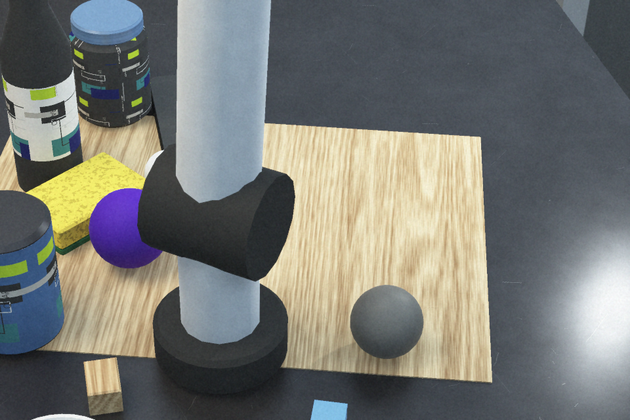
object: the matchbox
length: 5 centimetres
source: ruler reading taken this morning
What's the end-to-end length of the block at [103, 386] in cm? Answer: 4
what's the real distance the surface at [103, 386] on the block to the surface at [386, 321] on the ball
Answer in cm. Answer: 21.4
